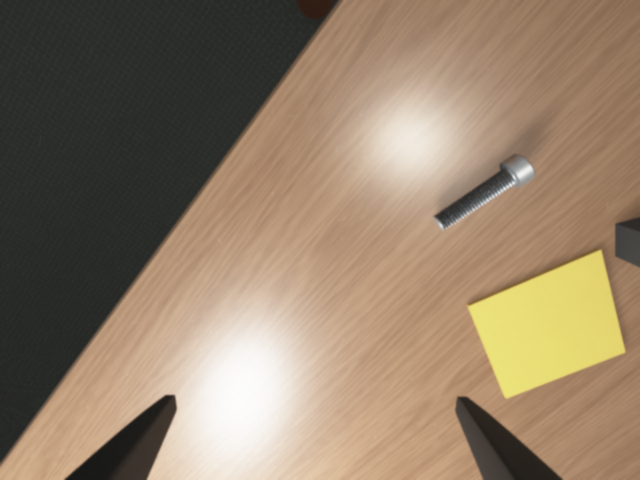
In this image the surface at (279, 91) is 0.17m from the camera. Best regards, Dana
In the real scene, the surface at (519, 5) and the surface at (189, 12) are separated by 0.77m, point to point.
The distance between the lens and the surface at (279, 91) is 0.17m.
